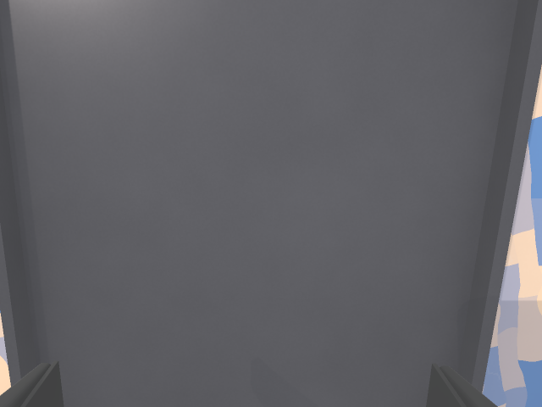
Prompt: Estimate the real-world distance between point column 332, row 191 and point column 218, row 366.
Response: My estimate is 0.082 m.

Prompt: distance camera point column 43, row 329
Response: Approximately 0.156 m.

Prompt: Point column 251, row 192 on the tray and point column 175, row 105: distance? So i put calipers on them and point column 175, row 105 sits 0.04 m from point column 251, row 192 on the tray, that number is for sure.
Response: Straight line: 0.04 m.

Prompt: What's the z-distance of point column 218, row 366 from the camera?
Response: 0.167 m.

